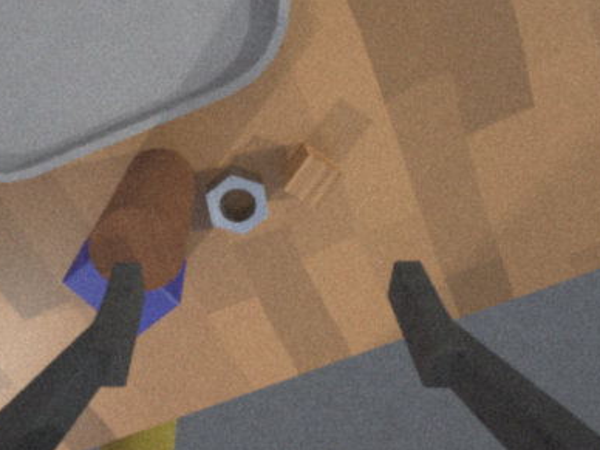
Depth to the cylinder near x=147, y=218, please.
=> roughly 19.3 cm
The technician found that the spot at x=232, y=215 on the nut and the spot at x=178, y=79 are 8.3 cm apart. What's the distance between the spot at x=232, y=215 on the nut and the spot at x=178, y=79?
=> 8.3 cm
